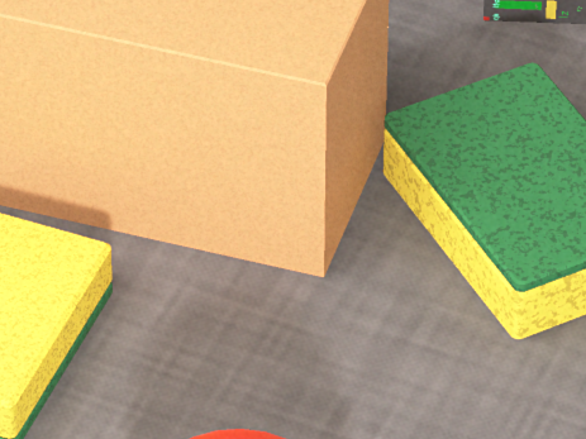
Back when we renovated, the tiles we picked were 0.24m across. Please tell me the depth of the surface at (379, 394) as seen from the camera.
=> about 1.54m
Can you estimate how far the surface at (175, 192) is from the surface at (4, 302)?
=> about 0.08m
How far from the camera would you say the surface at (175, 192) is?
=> about 1.58m
